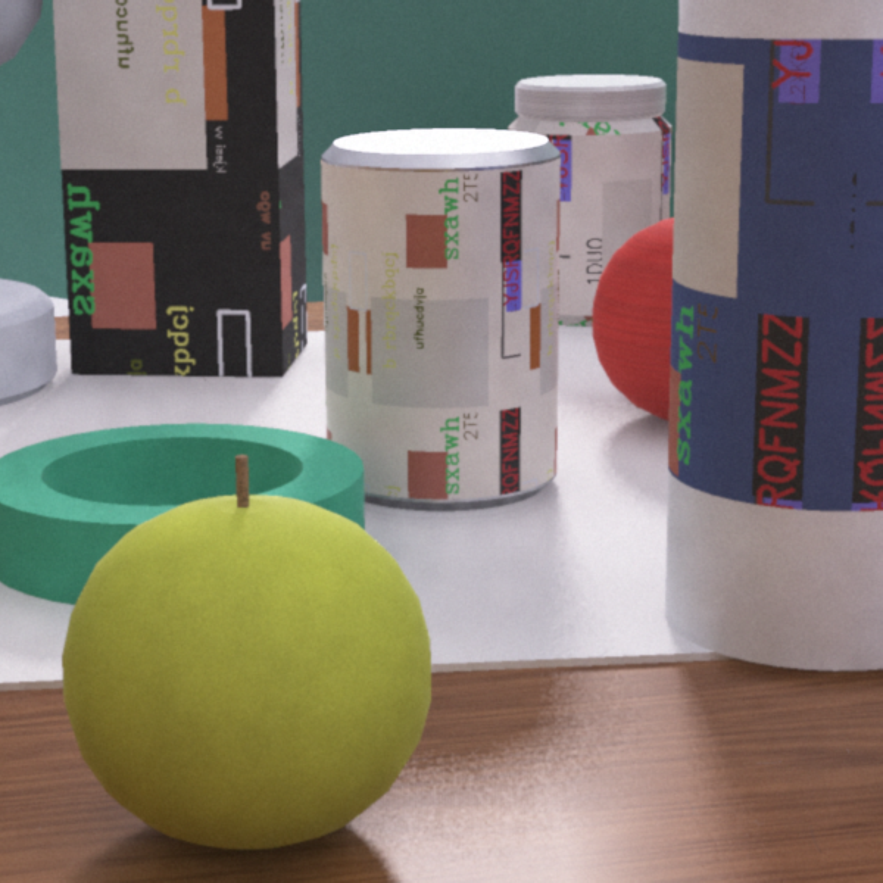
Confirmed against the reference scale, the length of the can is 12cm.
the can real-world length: 12cm
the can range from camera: 62.2cm
